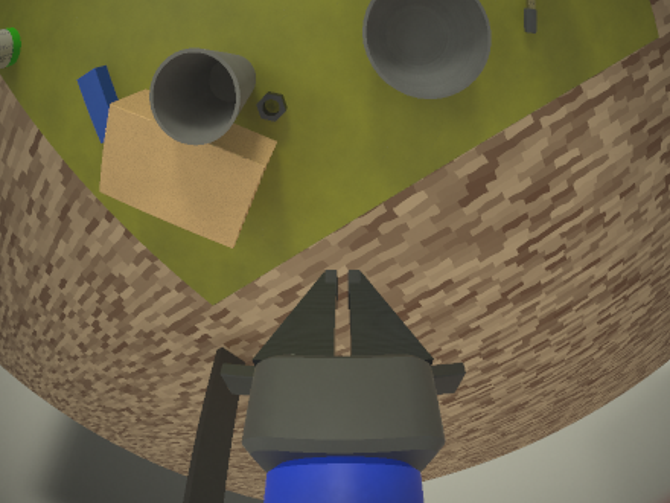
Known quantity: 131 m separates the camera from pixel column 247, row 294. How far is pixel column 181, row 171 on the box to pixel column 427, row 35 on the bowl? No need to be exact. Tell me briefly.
Just about 26 cm.
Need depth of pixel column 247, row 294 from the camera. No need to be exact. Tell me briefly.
I think there's been a mix-up: it looks like 131 cm, not 131 m.
